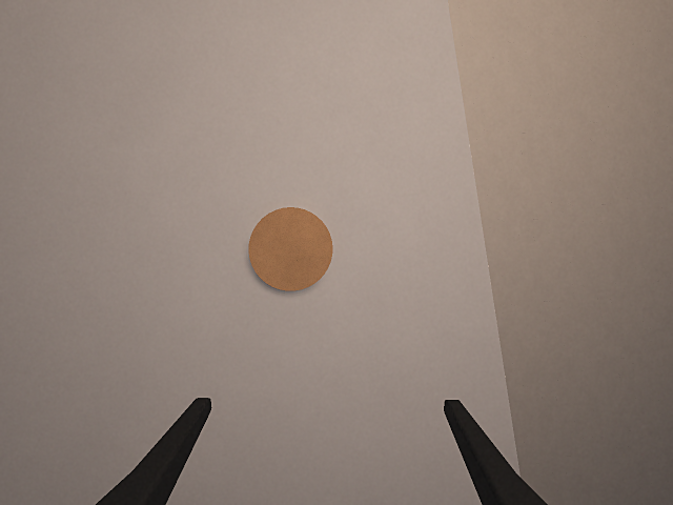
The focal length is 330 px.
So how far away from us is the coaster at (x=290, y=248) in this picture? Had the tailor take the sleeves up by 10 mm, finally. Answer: The z-distance from the camera to the coaster at (x=290, y=248) is 403 mm.
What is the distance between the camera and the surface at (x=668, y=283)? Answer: The camera sees the surface at (x=668, y=283) at a depth of 1427 mm.
